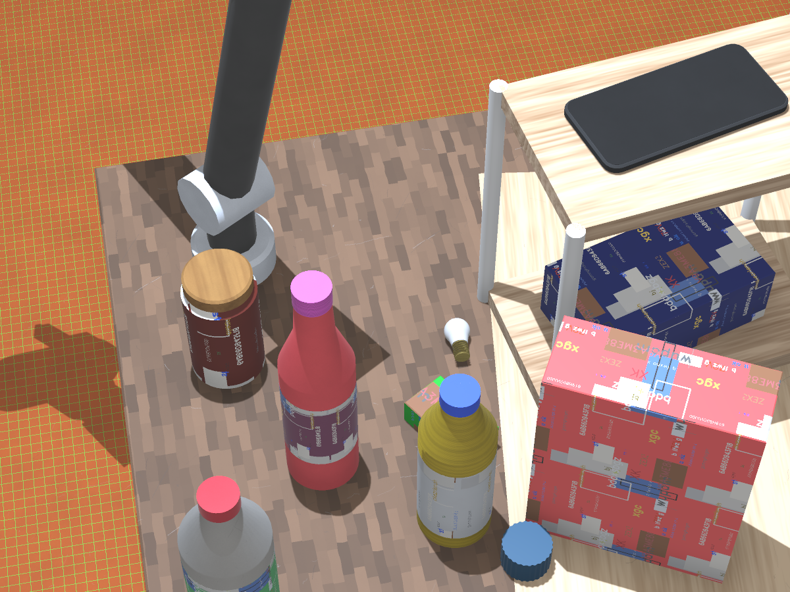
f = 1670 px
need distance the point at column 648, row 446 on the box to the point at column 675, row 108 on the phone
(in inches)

About 10.1 inches, straight-line.

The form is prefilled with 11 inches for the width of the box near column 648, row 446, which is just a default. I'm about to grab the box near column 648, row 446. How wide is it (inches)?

Around 6.3 inches, I'd say.

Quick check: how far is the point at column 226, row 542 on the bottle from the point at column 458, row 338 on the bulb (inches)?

Somewhere around 13.9 inches.

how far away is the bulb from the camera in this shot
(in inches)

I'd estimate 56.8 inches.

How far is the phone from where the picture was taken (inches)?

About 49.6 inches from the camera.

